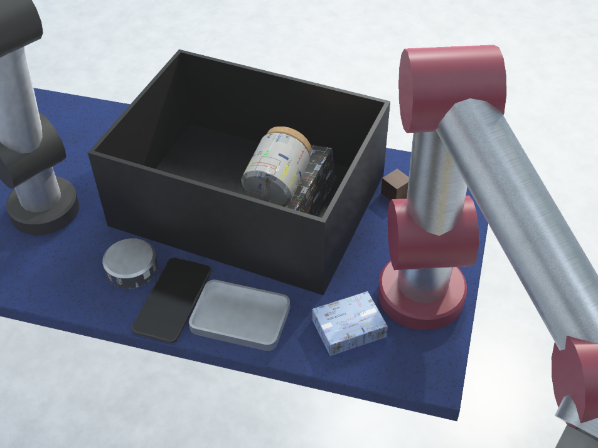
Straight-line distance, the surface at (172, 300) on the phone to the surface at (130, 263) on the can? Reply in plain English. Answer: The segment joining the surface at (172, 300) on the phone and the surface at (130, 263) on the can has a length of 9.2 cm.
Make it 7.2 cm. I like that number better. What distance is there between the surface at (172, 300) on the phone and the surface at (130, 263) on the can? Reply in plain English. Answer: The direct distance between the surface at (172, 300) on the phone and the surface at (130, 263) on the can works out to 9.2 cm.
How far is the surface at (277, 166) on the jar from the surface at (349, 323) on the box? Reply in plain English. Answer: In the real scene, the surface at (277, 166) on the jar and the surface at (349, 323) on the box are separated by 26.6 cm, point to point.
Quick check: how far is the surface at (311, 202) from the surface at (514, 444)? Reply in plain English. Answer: As the crow flies, the surface at (311, 202) to the surface at (514, 444) is 89 cm.
